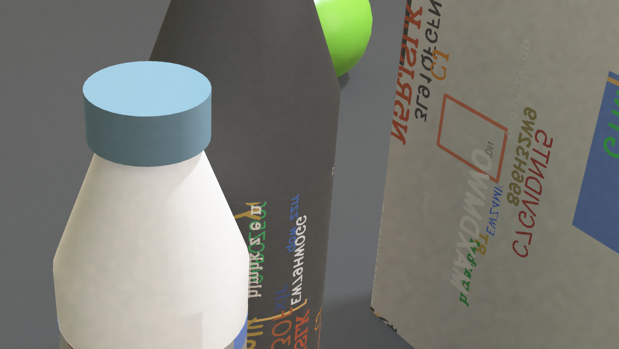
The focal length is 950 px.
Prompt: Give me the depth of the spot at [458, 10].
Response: 32.3 cm

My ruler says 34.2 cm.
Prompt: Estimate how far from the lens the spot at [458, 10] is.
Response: 34.2 cm

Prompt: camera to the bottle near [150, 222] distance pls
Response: 23.7 cm

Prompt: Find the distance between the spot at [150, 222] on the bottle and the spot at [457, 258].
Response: 17.4 cm

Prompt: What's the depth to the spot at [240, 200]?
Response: 28.8 cm

